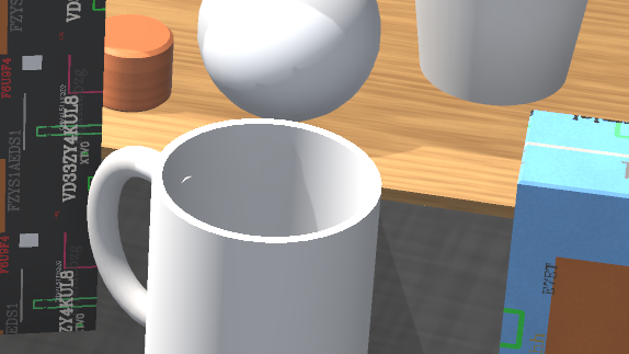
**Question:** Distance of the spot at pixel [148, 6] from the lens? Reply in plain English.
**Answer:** Approximately 127.5 cm.

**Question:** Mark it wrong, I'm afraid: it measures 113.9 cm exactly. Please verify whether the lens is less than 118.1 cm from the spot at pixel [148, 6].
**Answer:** Yes

